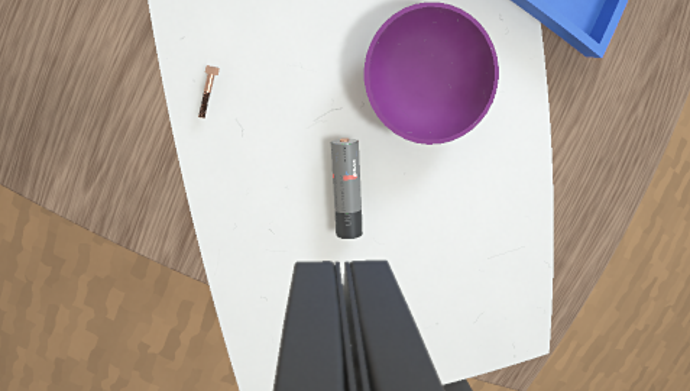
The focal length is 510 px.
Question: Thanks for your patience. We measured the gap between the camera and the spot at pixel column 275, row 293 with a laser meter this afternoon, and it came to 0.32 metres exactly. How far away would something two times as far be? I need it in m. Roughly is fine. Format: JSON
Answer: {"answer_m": 0.64}

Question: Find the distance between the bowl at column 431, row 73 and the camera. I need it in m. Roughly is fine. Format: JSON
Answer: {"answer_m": 0.29}

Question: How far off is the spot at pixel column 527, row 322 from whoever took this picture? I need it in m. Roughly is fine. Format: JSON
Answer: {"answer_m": 0.36}

